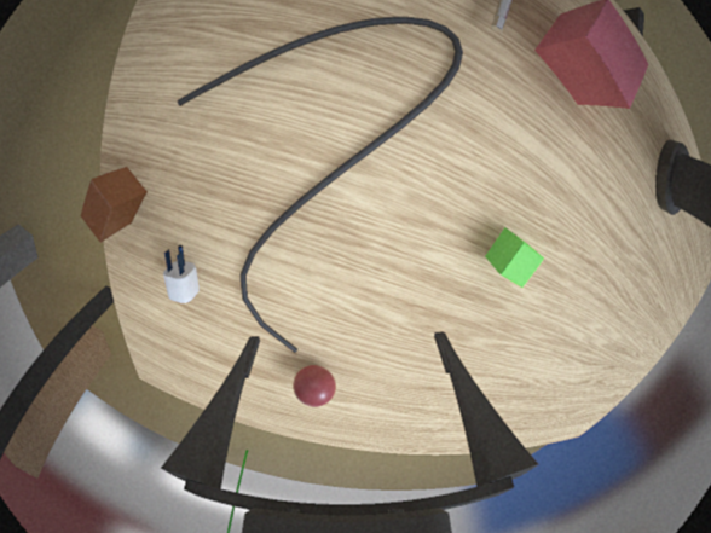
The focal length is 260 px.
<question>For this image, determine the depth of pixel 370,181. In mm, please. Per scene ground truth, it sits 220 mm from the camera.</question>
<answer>220 mm</answer>
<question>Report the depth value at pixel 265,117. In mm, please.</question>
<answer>190 mm</answer>
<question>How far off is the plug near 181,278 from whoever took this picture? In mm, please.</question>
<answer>233 mm</answer>
